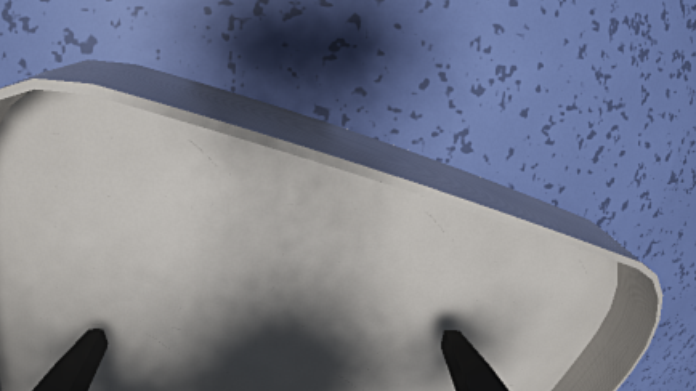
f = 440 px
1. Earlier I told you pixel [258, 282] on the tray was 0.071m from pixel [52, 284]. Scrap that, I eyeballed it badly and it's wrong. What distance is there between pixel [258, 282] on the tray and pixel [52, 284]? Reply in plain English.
Around 0.067m.
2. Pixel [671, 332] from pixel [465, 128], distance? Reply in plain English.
It's about 0.183m.
